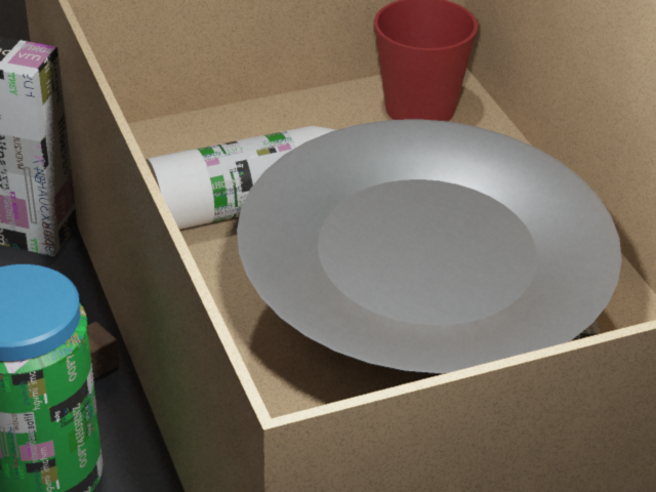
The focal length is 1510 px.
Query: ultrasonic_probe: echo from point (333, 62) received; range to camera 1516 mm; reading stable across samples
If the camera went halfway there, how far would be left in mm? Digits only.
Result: 758
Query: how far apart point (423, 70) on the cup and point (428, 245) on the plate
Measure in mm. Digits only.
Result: 297
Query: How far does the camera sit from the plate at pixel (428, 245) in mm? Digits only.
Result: 1171
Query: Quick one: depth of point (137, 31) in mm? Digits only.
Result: 1413
